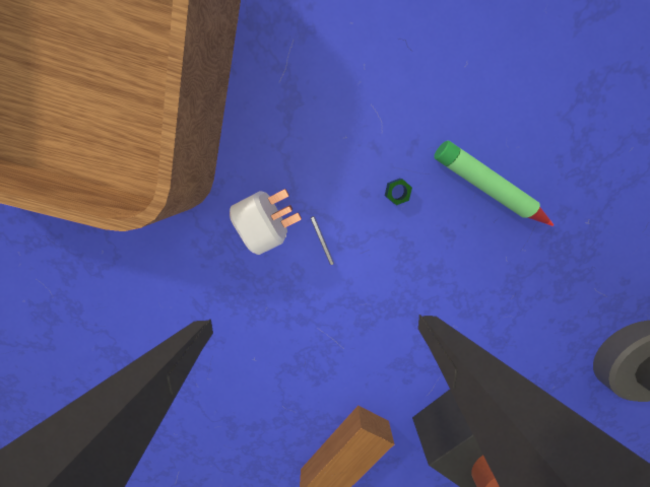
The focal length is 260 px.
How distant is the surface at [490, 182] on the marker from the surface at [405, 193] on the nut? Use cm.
approximately 6.5 cm
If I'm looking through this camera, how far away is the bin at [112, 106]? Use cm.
approximately 20.5 cm
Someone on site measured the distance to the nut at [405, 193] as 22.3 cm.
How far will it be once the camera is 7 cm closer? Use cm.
15.3 cm
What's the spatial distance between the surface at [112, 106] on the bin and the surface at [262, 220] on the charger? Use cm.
approximately 15.1 cm
